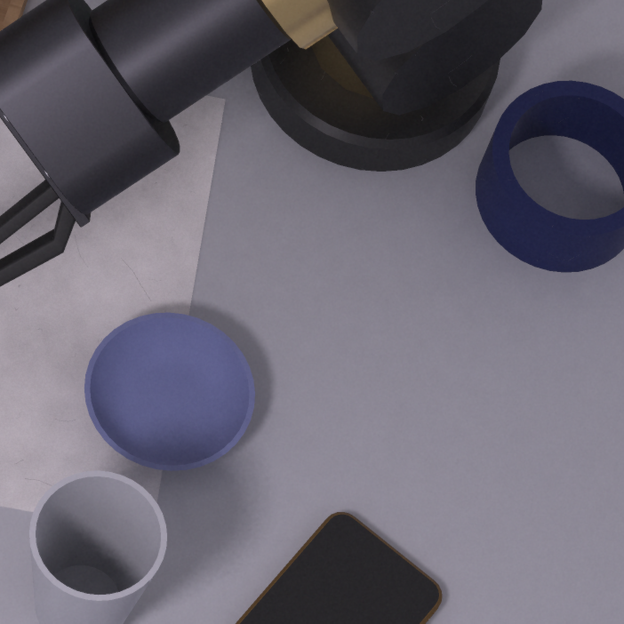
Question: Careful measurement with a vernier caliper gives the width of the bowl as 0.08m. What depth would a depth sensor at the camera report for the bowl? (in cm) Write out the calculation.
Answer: Real size ≈ 8.0 cm (from the question)
Edge pixels: (84, 392), (254, 392)
Size in the image = 254 − 84 = 170 px
Focal length ≈ 3190 px
Depth = focal length × real size ÷ size in the image = 3190 × 8.0 ÷ 170 = 150.1 cm
